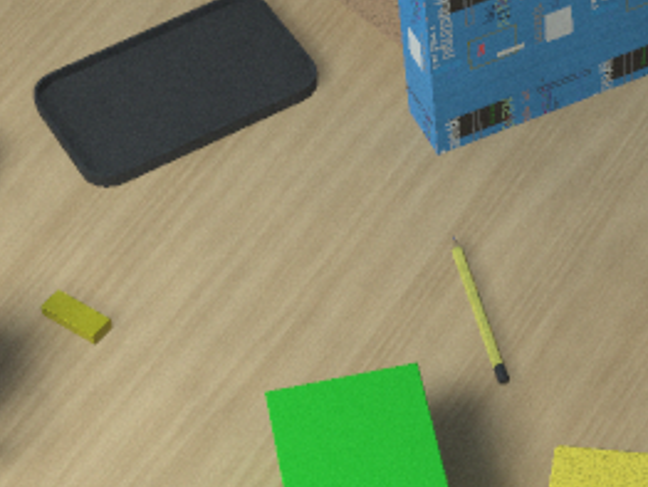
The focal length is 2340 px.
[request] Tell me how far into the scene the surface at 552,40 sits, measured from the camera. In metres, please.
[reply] 1.68 m.
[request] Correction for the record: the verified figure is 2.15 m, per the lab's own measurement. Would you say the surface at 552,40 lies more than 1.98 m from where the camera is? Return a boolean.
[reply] True
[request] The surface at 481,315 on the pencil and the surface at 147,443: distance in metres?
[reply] 0.31 m.
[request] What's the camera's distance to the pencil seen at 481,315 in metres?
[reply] 2.06 m.
